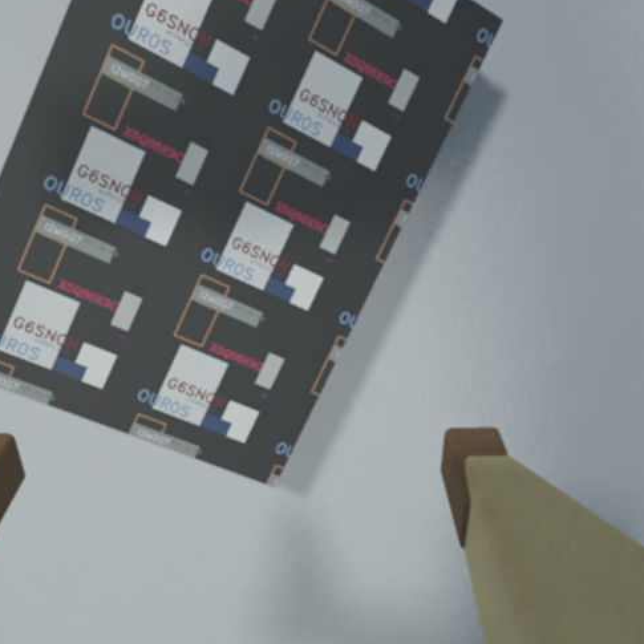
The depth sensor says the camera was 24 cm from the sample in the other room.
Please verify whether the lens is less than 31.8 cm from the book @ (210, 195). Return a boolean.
True
